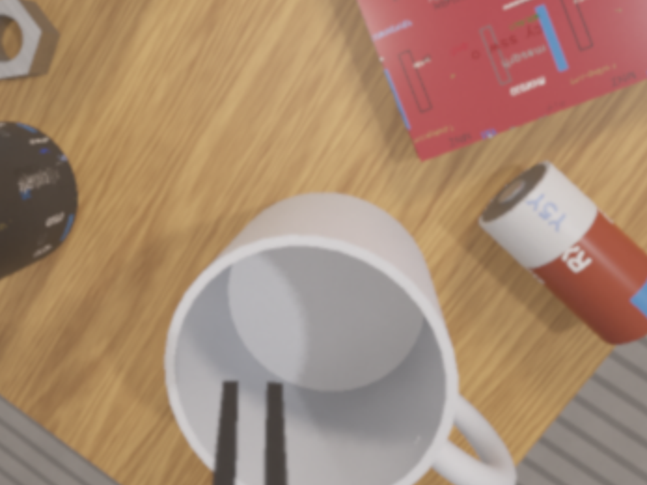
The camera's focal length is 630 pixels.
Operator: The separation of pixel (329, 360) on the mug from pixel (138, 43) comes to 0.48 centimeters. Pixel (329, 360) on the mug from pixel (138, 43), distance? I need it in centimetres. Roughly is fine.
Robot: 0.48 centimeters can't be right. It looks like about 16 centimeters.
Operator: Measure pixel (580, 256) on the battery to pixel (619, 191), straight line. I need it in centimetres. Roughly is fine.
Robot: I get 4 centimeters.
